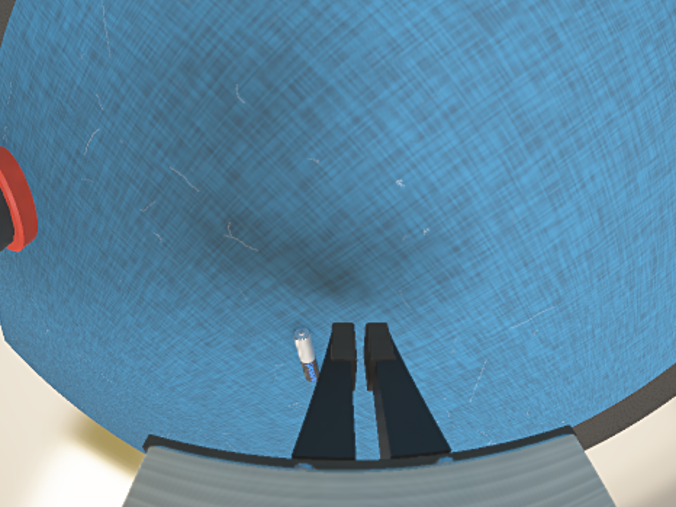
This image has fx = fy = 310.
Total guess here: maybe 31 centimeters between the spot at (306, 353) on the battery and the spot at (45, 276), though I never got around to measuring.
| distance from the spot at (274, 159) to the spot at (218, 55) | 5.1 centimeters |
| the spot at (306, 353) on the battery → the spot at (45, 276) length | 25.9 centimeters |
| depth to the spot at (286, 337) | 18.7 centimeters |
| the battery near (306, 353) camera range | 17.7 centimeters |
